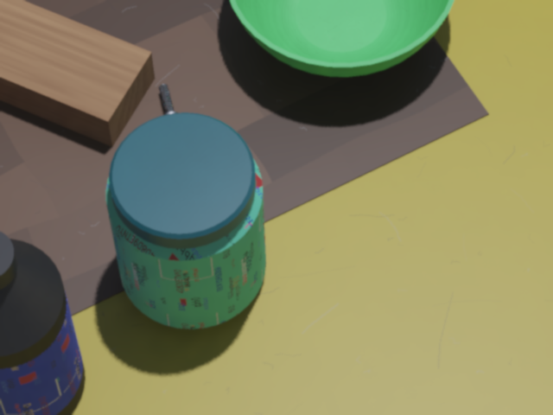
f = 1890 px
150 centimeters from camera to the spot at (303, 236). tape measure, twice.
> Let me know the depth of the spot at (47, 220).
150.9 centimeters
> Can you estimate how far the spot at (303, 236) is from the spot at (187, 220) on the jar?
18.3 centimeters
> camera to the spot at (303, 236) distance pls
150 centimeters
